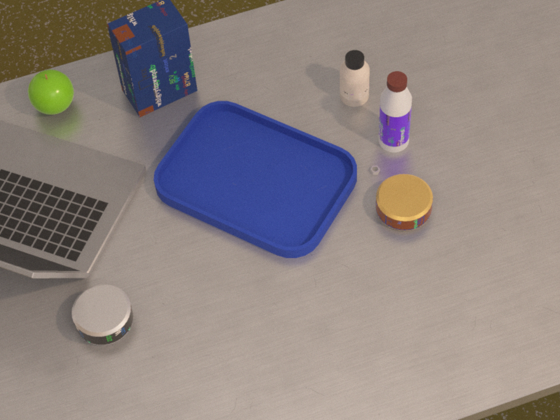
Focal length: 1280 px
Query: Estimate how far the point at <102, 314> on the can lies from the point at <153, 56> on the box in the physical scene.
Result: 42 cm
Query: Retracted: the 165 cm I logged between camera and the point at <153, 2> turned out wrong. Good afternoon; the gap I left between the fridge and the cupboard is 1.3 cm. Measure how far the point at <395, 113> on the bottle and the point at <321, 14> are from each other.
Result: 33 cm
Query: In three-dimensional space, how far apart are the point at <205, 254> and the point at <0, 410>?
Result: 37 cm
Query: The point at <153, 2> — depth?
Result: 340 cm
